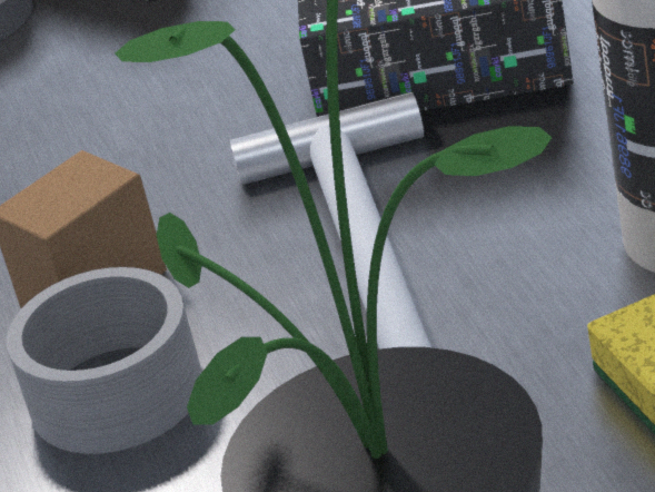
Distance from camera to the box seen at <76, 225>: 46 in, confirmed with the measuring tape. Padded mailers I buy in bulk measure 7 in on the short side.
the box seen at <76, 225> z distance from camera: 46 in.
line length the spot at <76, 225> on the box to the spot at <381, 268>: 7 in.
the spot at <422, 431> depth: 35 in.
